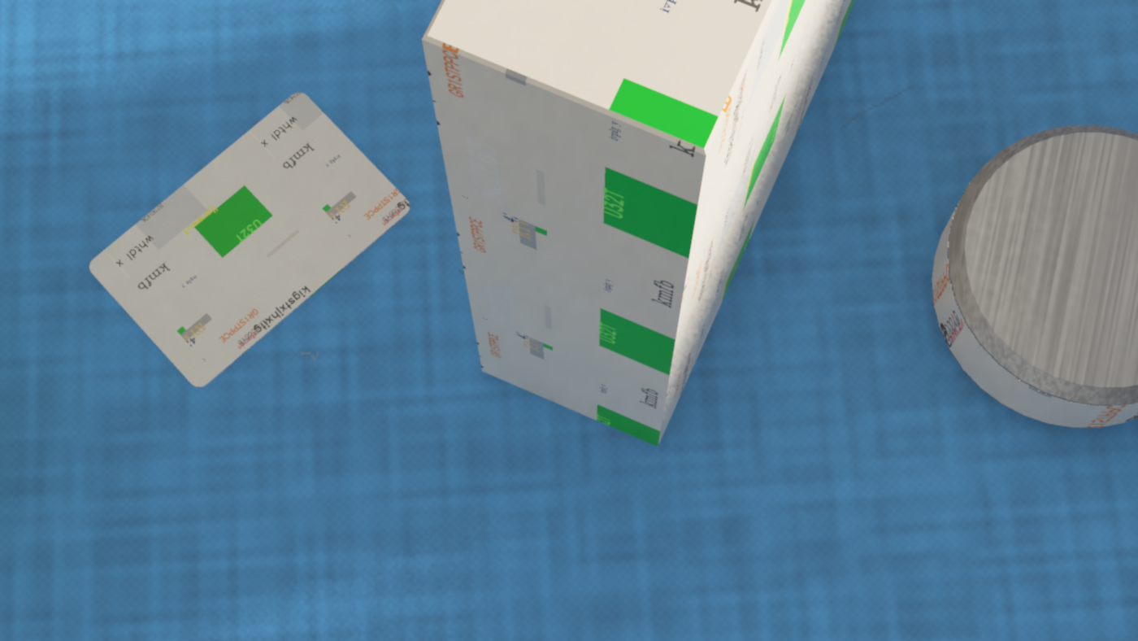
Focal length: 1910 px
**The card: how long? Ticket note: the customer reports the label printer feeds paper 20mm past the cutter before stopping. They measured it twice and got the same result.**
86mm

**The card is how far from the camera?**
584mm

